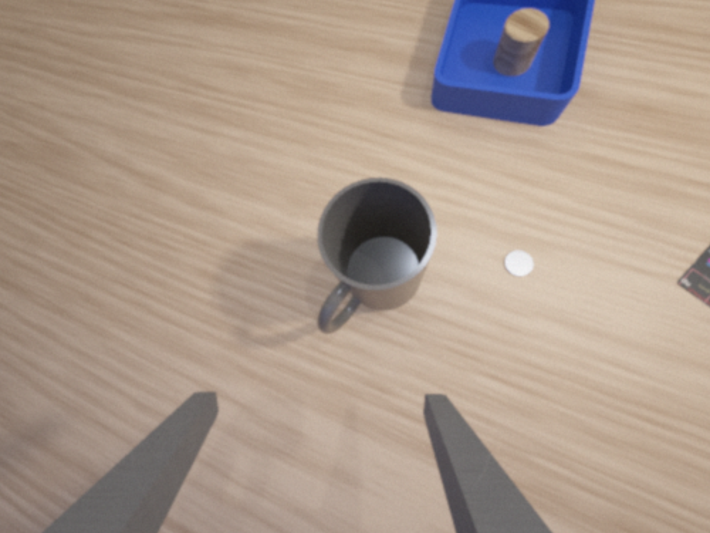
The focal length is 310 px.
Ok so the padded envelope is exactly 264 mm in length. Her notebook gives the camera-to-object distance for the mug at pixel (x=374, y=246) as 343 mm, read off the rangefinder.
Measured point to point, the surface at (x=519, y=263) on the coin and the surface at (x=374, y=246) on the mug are 150 mm apart.
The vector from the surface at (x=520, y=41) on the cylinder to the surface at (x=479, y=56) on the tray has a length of 63 mm.
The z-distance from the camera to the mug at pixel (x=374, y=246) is 343 mm.
